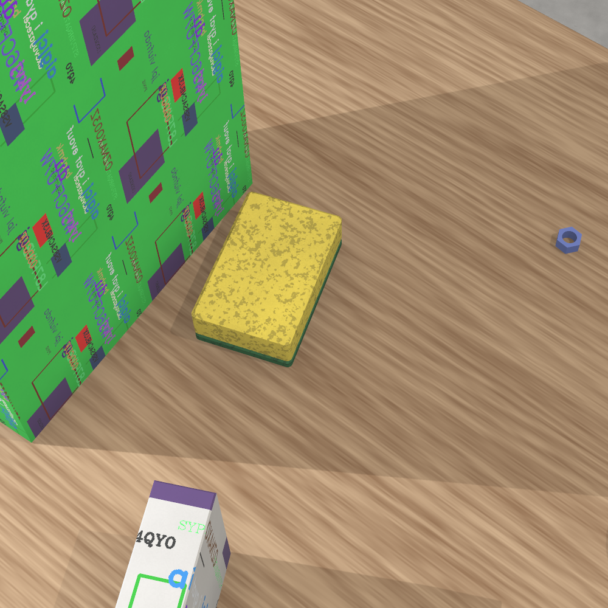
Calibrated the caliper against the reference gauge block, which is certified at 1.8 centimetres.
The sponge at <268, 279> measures 6 centimetres across.
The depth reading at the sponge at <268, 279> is 64 centimetres.
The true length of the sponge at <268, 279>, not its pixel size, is 9 centimetres.
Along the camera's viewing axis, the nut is 68 centimetres out.
